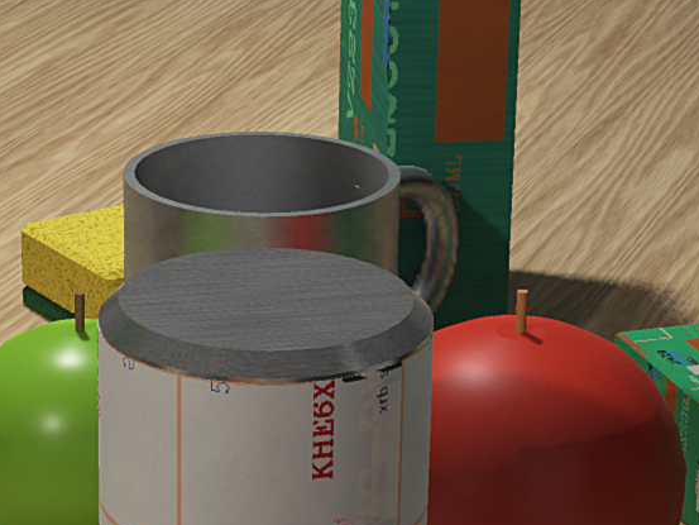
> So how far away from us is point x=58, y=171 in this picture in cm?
101.5 cm
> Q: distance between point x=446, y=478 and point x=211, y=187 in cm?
18.7 cm
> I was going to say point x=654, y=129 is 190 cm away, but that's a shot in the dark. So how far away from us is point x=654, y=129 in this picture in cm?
107.9 cm
